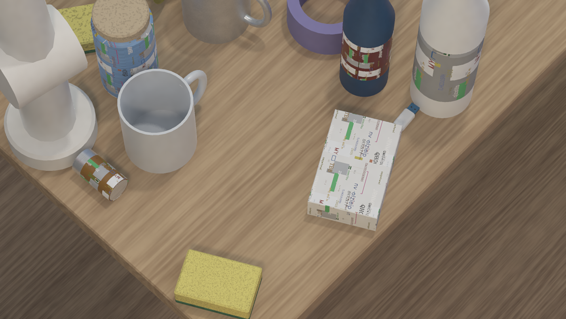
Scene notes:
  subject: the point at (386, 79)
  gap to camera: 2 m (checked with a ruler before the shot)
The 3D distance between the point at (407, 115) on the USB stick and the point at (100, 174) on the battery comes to 0.4 m.
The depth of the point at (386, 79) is 2 m.
